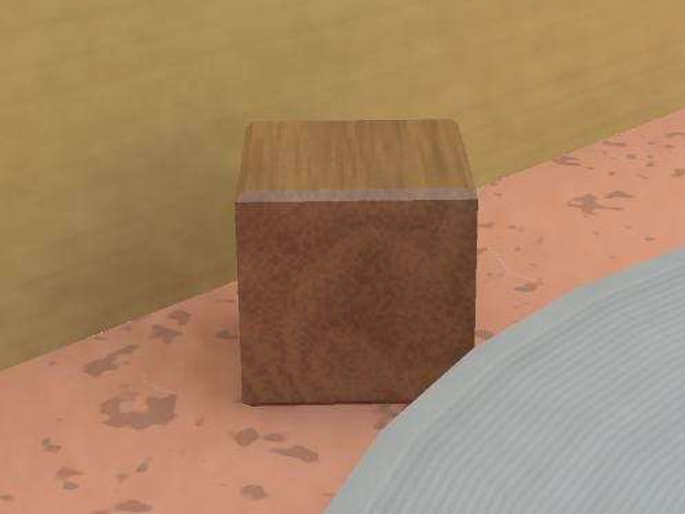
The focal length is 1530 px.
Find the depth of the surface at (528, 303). 226 mm
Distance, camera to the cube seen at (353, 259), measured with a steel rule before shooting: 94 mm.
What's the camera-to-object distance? 94 mm
